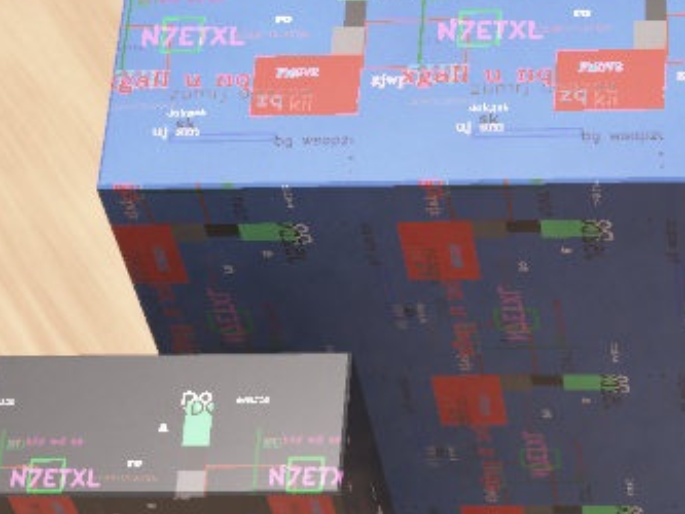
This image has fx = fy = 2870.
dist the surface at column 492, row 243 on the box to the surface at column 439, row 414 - 8 cm.
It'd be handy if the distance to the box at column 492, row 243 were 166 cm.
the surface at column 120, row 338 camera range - 87 cm.
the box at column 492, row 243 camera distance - 66 cm.
